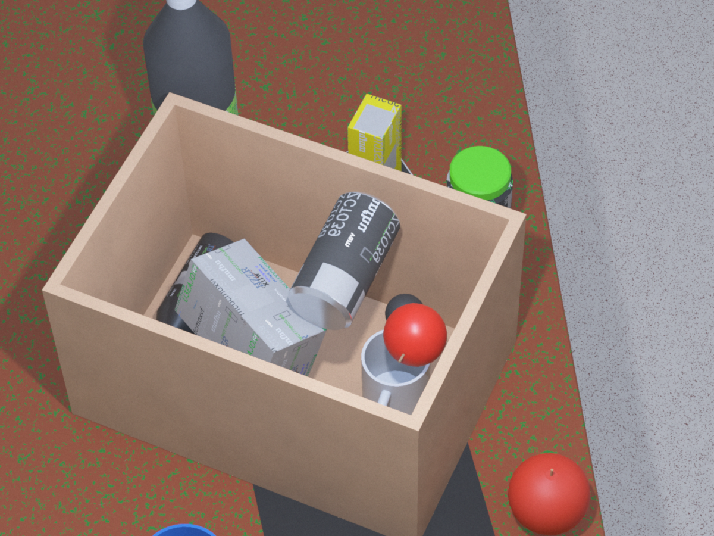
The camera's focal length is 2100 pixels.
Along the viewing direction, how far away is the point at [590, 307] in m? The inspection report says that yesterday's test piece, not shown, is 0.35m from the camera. 3.21
